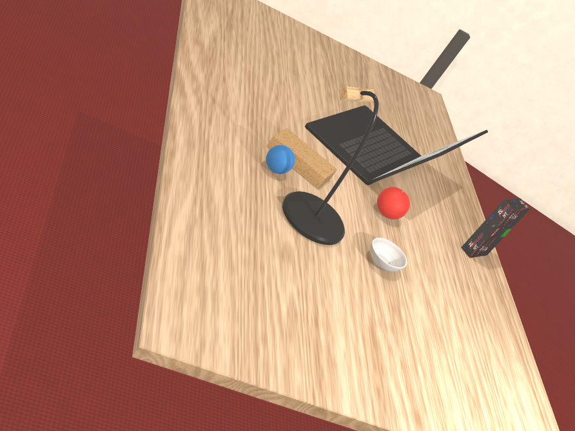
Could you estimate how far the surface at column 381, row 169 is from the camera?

7.2 feet

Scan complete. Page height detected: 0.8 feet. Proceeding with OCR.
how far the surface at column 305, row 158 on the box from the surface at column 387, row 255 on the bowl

1 foot

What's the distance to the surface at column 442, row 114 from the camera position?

9 feet

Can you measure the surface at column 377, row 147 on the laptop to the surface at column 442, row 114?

1.8 feet

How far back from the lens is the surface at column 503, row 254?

13.7 feet

